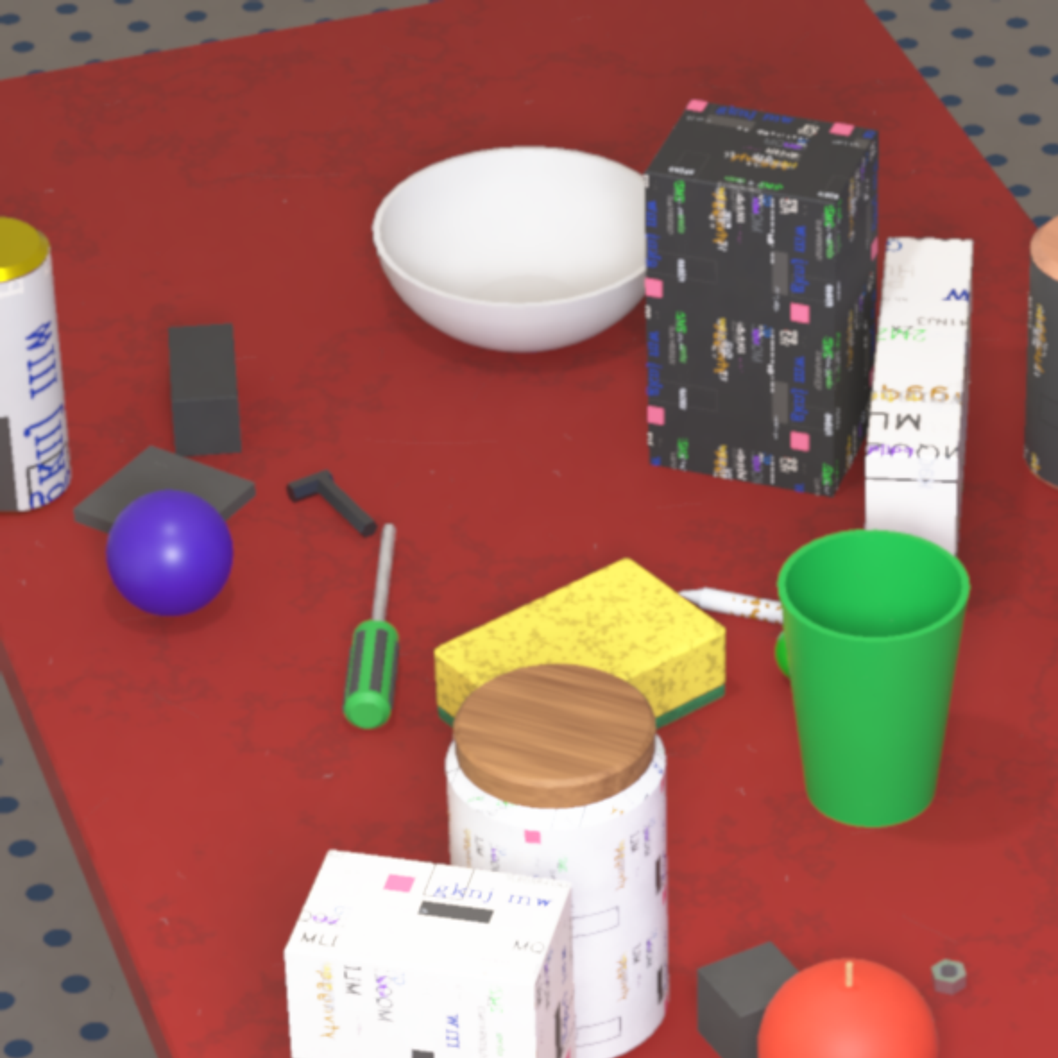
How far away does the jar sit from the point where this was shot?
Roughly 2.04 metres.
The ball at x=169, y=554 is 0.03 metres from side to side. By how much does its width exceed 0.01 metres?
0.02 metres.
